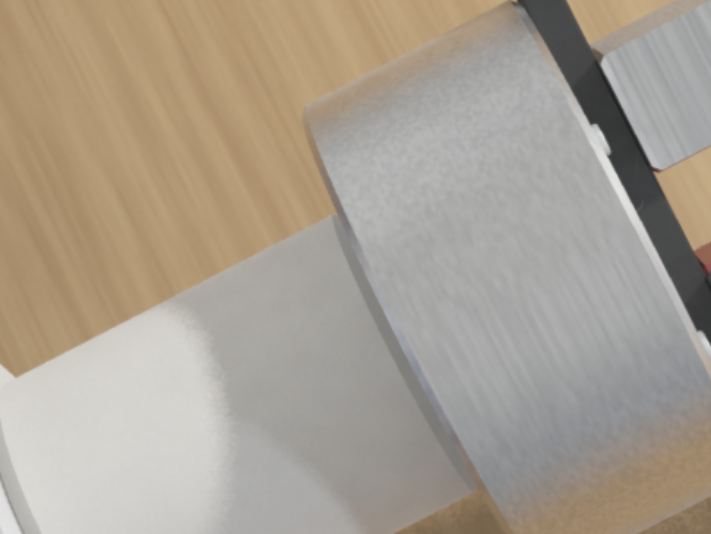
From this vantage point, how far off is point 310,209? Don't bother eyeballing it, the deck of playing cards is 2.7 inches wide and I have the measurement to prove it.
18.1 inches
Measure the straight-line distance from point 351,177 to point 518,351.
1.3 inches
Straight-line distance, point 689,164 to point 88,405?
6.1 inches
